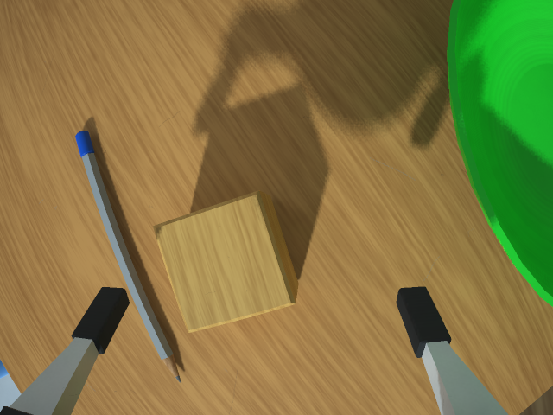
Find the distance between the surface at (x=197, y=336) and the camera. 6.8 inches
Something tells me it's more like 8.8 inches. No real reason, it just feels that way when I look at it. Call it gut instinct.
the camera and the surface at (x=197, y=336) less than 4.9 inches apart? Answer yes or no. no
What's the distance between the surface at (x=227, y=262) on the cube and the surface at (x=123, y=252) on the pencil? 2.8 inches
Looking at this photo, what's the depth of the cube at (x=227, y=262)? 5.1 inches
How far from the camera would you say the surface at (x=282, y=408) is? 6.6 inches
